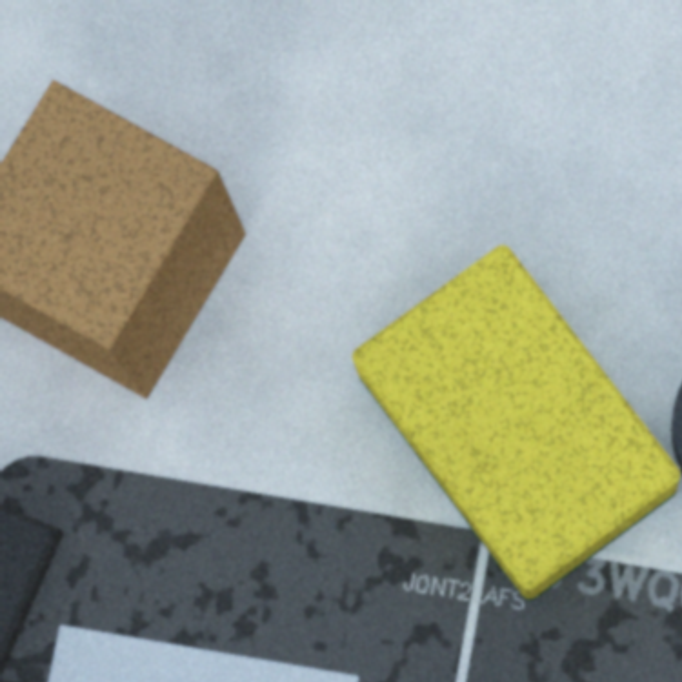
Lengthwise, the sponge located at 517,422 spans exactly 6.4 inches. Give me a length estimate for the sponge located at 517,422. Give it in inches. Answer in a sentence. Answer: The longest visible dimension of the sponge located at 517,422 is 6.4 inches.
